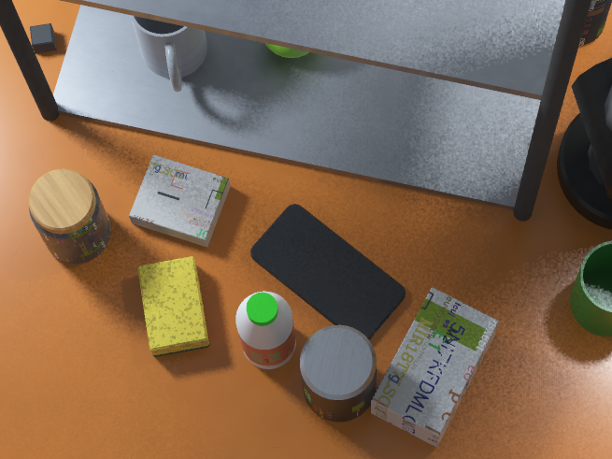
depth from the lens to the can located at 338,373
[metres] about 1.7m
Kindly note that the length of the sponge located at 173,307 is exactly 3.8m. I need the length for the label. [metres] Roughly 0.1m. The 3.8m figure must have the wrong number or unit.
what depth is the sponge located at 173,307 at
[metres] about 1.81m
